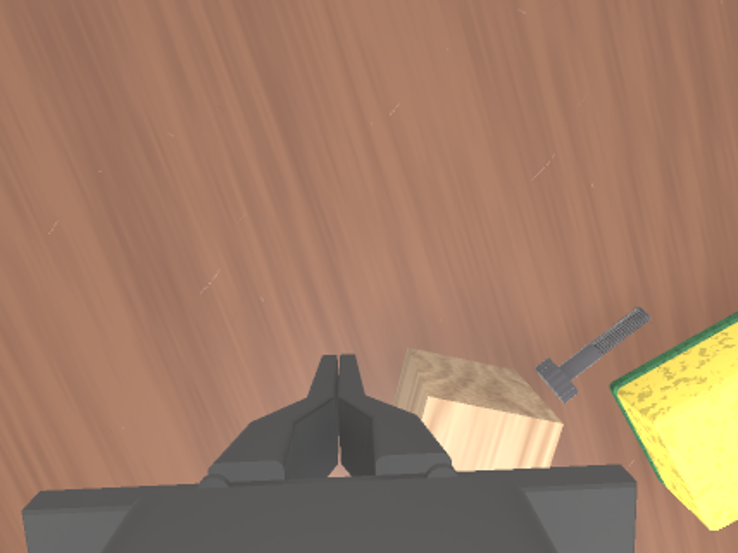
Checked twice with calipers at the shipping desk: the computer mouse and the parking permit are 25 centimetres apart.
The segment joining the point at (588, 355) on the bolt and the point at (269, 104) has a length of 17.3 centimetres.
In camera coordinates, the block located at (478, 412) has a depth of 19.4 centimetres.
